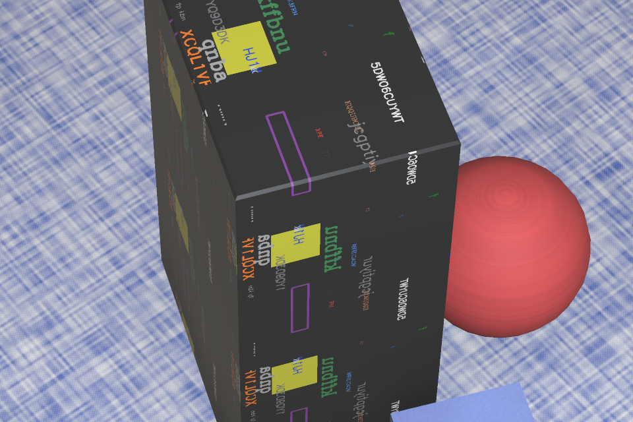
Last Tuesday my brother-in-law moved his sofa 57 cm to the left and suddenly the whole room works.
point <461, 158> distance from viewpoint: 86 cm
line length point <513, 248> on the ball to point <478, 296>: 2 cm
